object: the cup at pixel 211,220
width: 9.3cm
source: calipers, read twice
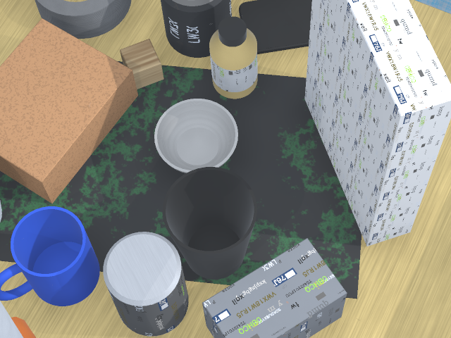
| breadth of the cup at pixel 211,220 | 9.3cm |
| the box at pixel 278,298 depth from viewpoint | 99.7cm |
